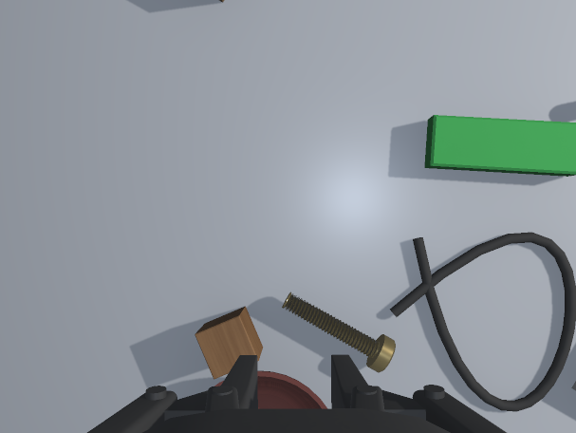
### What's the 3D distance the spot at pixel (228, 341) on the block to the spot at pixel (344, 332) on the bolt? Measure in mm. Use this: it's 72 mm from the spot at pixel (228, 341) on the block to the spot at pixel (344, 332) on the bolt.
72 mm.

